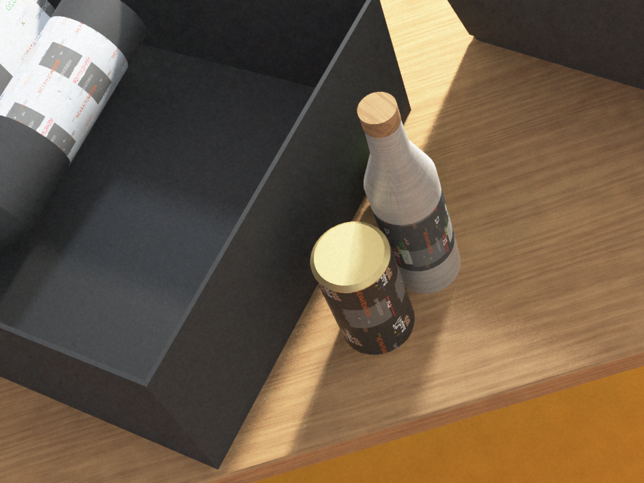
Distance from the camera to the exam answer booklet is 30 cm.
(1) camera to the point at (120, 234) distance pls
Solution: 115.6 cm
